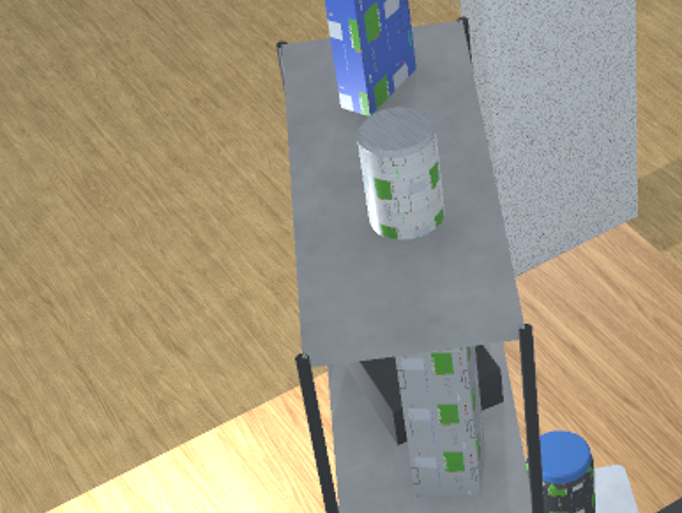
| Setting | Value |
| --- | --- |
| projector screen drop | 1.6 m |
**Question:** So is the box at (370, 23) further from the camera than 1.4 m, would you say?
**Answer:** yes

